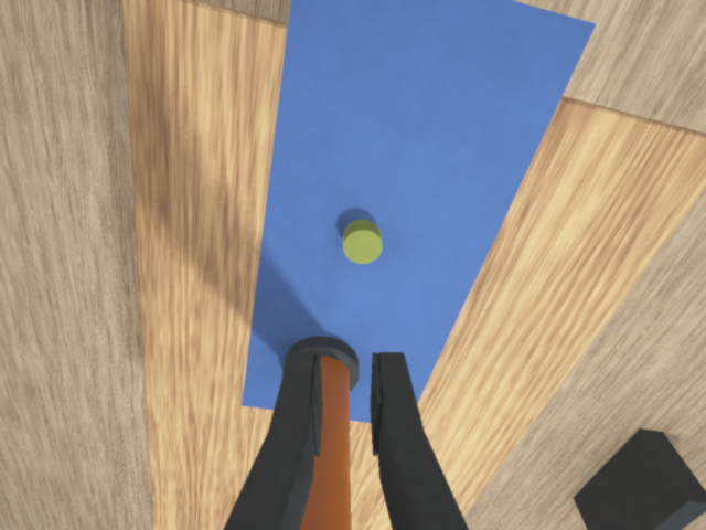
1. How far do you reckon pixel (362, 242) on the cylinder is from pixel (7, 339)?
166.2 cm
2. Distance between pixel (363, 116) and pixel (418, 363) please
29.7 cm
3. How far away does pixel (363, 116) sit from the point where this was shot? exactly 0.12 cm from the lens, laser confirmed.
That 0.12 cm doesn't fit this picture. I'd estimate 34.1 cm.
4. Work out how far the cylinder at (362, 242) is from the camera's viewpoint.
38.1 cm
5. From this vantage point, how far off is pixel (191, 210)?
38.6 cm
